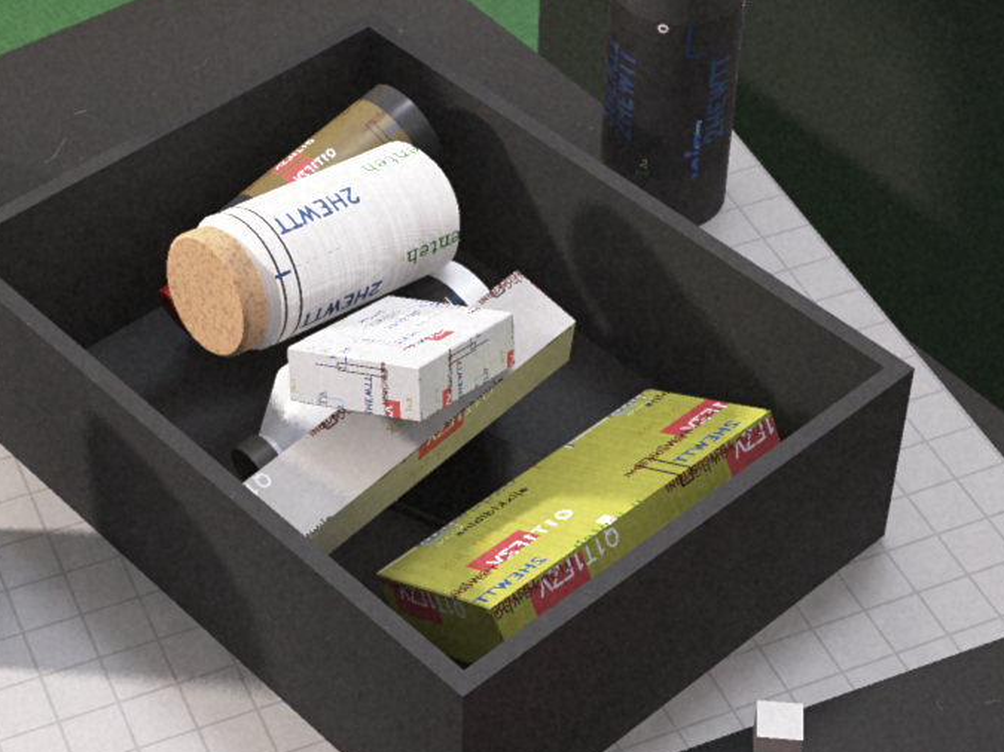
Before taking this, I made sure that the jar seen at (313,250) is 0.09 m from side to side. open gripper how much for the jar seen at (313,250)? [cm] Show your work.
Real size ≈ 9.0 cm, as given
No estimate is needed, so the answer is 9.0 cm.
